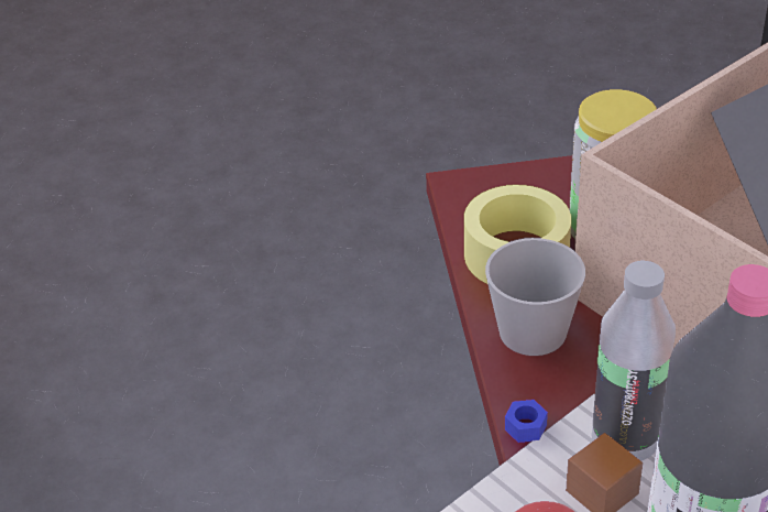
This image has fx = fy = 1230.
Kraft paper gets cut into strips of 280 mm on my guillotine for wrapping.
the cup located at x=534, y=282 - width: 86 mm
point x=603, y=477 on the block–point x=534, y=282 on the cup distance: 246 mm
